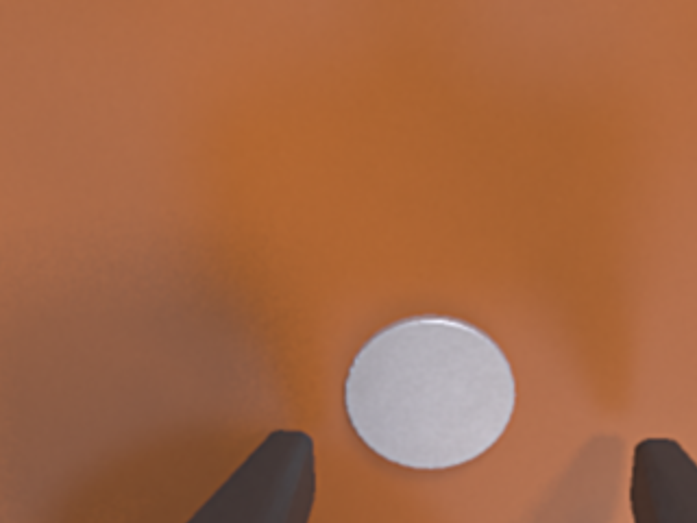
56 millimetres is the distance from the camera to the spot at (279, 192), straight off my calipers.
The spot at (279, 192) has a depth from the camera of 56 millimetres.
